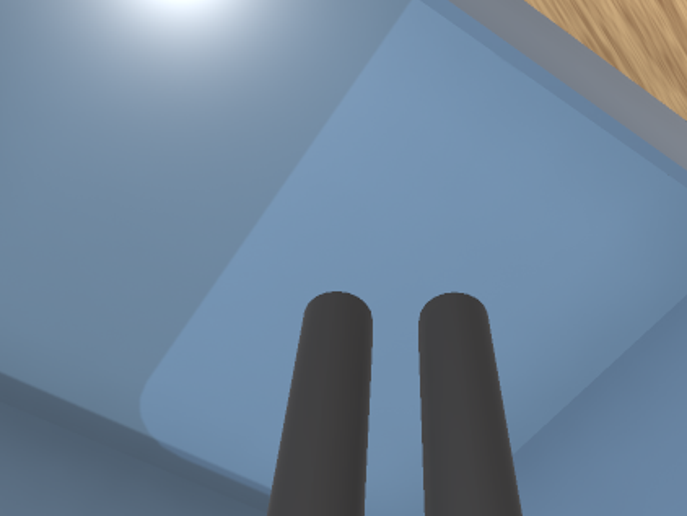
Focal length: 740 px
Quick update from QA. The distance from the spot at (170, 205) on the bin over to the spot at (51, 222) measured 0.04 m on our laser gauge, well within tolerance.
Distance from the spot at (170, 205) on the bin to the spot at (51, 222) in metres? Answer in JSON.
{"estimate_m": 0.04}
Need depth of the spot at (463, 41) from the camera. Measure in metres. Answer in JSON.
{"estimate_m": 0.21}
